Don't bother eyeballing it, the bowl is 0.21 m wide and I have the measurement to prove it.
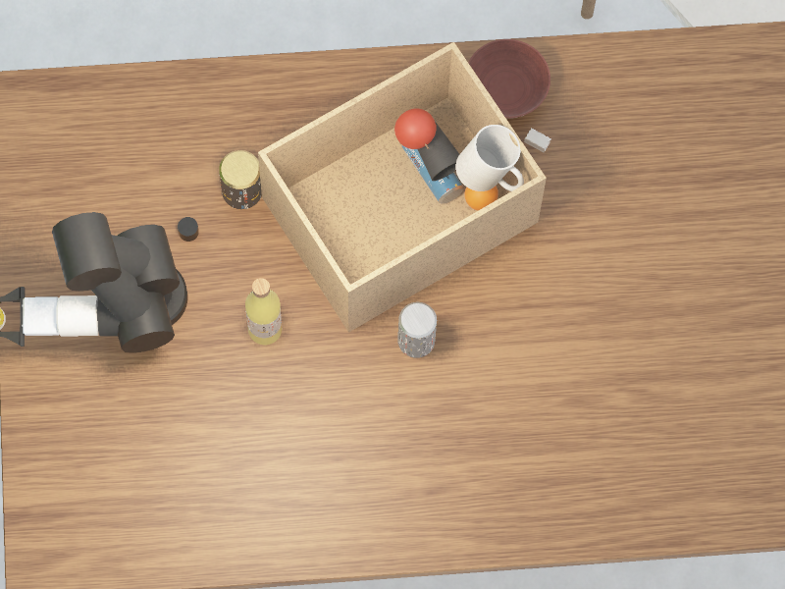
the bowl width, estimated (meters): 0.21
